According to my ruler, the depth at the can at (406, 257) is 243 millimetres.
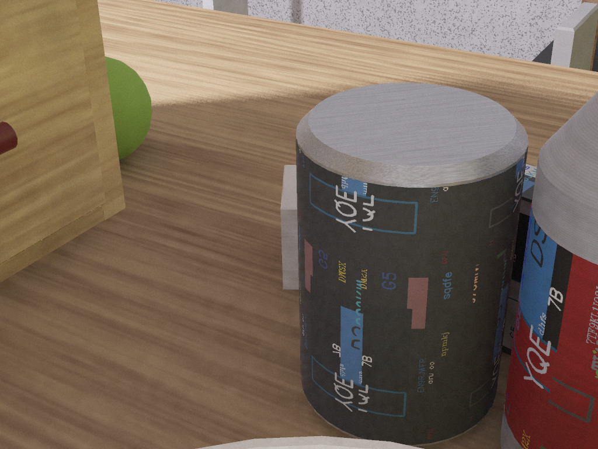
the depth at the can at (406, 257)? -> 243 millimetres
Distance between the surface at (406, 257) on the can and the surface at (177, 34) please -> 471 millimetres
